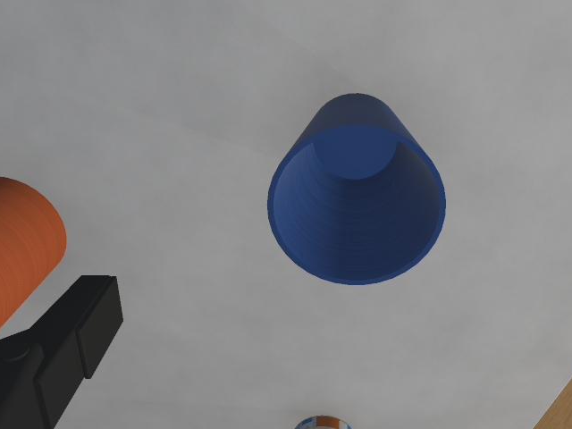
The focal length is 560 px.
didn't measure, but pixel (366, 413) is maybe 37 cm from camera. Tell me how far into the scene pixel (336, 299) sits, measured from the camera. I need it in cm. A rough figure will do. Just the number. 41
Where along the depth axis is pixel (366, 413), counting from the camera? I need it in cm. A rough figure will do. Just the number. 46
